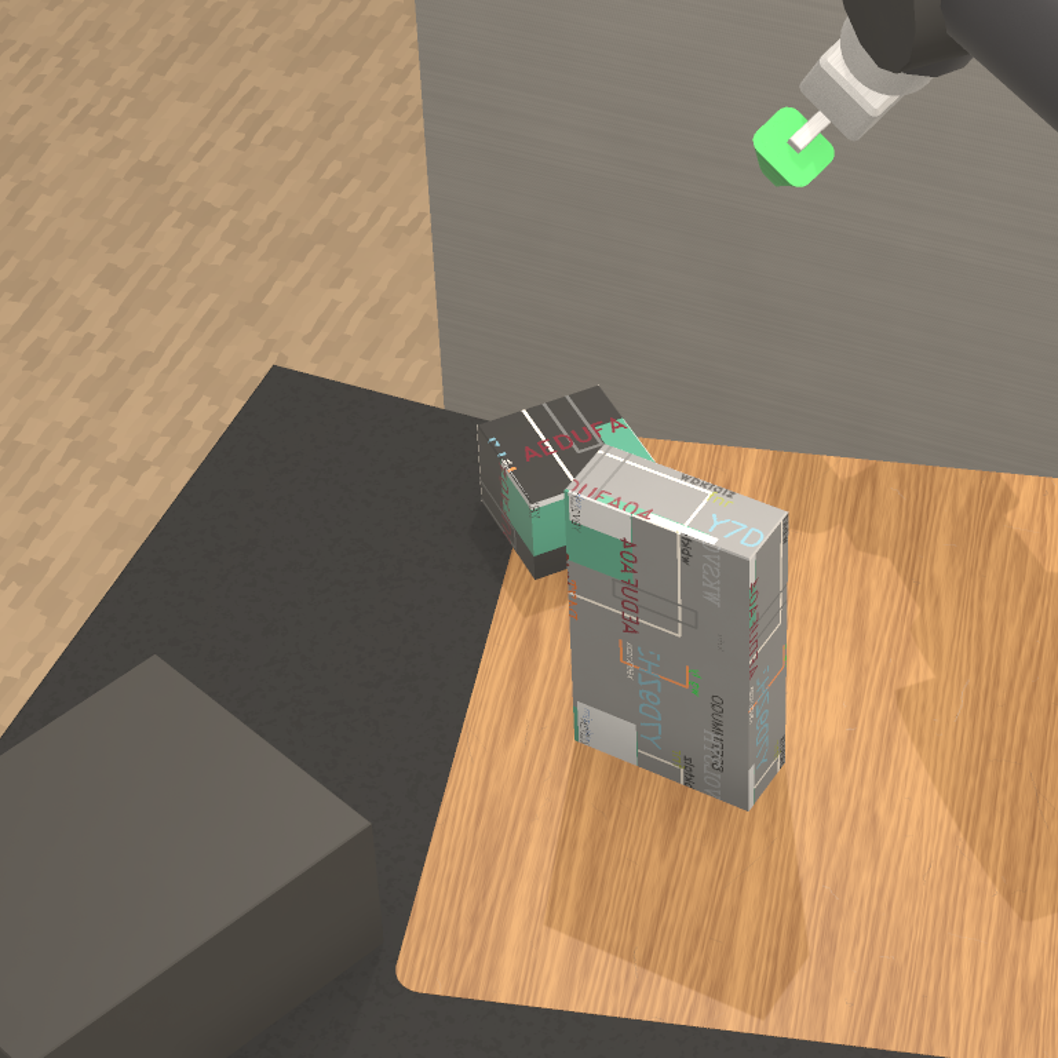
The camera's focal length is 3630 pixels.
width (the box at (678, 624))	0.1 m
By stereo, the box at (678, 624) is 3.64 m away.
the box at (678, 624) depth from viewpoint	3.64 m
